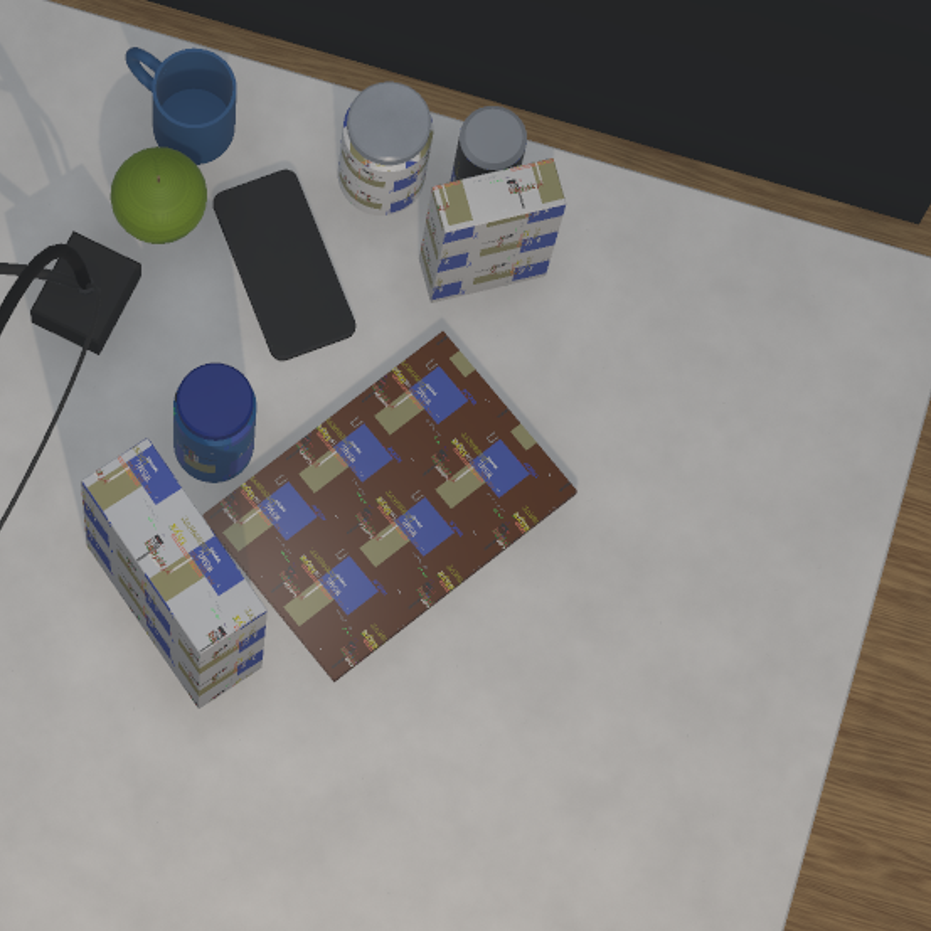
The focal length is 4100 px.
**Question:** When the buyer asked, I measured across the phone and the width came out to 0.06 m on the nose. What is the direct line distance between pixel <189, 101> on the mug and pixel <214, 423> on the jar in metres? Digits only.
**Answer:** 0.29

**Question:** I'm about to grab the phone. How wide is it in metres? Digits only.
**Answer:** 0.06

